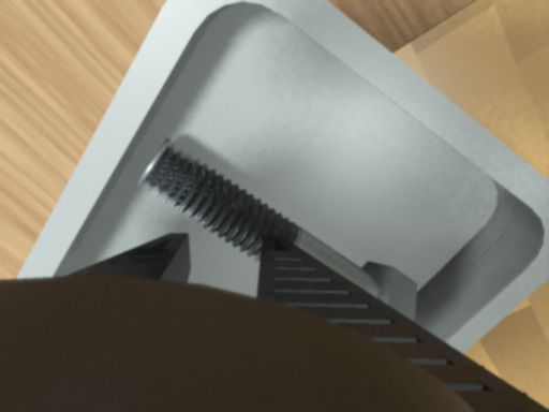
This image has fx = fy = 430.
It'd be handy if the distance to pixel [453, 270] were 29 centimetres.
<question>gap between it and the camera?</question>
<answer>14 centimetres</answer>
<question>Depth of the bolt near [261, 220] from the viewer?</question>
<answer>11.9 centimetres</answer>
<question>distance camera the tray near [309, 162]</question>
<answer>12.9 centimetres</answer>
